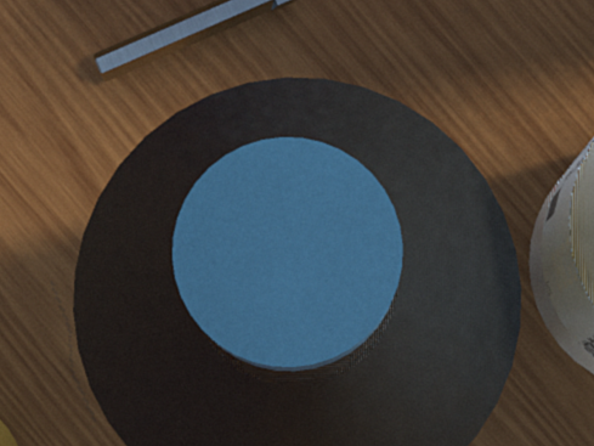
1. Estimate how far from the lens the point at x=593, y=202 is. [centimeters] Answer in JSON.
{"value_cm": 53.8}
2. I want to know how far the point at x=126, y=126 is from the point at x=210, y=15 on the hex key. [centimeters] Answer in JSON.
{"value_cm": 3.3}
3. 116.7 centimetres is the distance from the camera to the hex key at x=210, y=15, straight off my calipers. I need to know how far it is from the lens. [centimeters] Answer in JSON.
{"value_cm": 116.7}
